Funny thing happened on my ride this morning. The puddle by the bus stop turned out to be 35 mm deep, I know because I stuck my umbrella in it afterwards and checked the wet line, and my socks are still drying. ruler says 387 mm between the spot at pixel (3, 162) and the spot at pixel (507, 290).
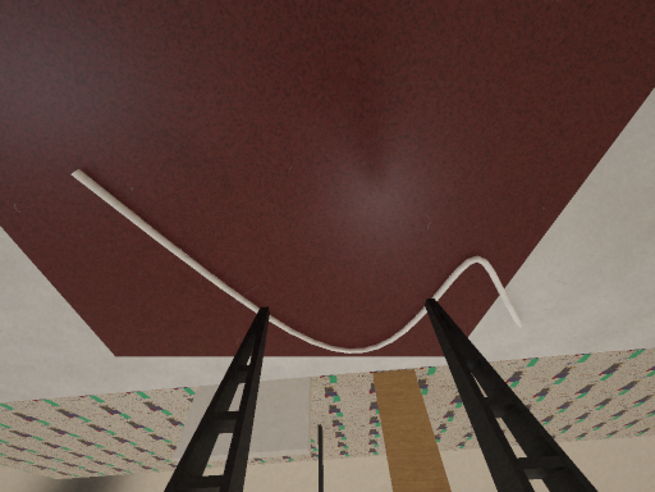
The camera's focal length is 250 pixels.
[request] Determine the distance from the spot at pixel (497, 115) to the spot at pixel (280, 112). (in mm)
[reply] roughly 123 mm
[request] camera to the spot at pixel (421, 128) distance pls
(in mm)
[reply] roughly 146 mm
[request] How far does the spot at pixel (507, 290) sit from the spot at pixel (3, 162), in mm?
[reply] 387 mm
